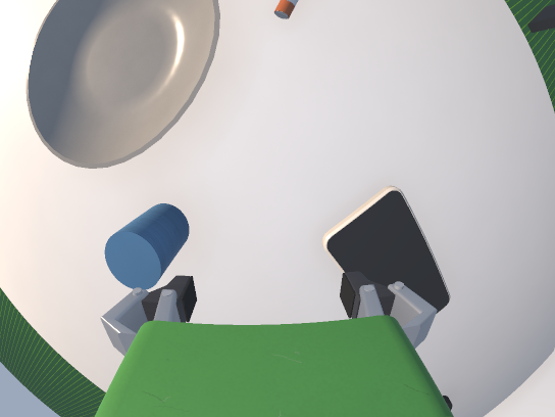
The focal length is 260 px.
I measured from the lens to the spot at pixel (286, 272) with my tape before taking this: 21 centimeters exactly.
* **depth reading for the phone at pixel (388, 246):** 19.7 centimeters
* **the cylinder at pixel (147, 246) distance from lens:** 13.2 centimeters
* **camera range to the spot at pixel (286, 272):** 21 centimeters
